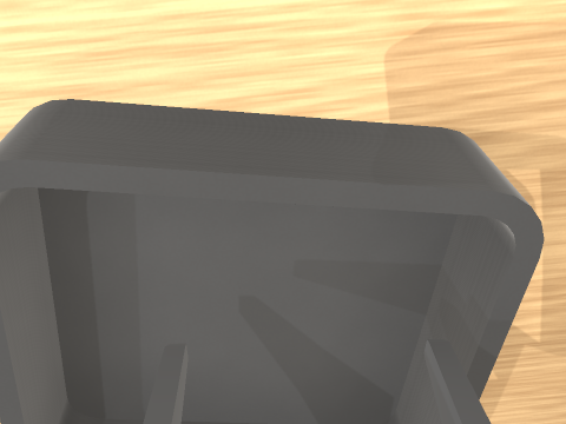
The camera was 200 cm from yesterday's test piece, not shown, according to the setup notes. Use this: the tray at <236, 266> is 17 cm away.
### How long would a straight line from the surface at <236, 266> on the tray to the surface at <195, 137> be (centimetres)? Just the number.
5.3

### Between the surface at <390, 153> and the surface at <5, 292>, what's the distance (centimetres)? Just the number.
10

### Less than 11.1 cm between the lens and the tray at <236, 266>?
No

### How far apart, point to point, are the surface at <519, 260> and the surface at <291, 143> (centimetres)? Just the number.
6.1

